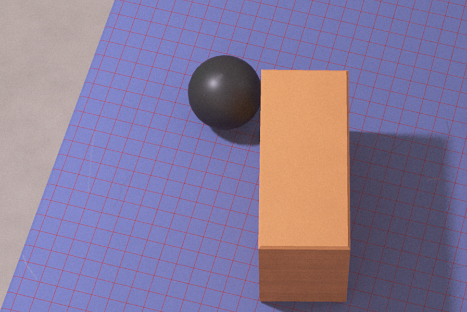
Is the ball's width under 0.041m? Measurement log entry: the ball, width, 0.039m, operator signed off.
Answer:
yes
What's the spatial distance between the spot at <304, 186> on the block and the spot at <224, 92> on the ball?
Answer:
0.087m
